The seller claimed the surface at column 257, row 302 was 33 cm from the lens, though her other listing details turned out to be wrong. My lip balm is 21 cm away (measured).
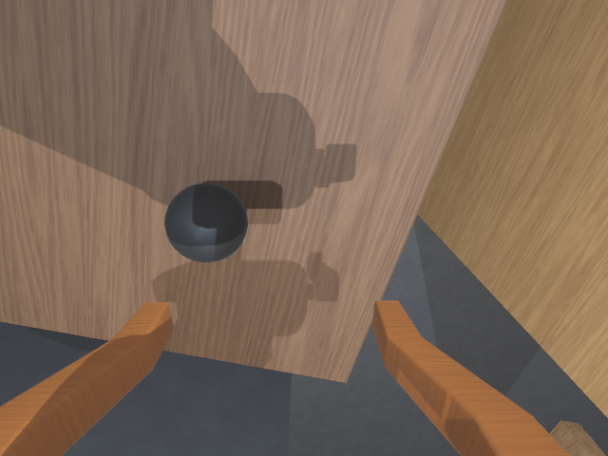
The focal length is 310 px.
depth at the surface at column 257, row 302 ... 28.7 cm
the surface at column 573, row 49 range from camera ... 57.2 cm
